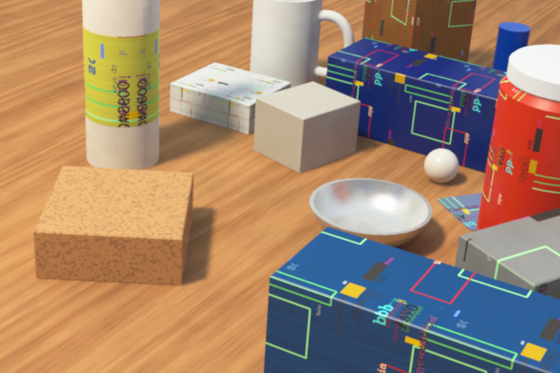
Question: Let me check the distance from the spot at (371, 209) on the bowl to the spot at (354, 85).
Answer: About 16.5 cm.

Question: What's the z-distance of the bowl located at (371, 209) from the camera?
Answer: About 79.3 cm.

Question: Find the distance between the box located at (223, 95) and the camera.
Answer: About 92.6 cm.

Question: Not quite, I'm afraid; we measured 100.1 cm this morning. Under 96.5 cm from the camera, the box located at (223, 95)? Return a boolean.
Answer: False

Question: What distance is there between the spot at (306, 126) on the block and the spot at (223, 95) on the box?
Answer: About 12.6 cm.

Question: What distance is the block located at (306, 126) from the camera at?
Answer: About 90.9 cm.

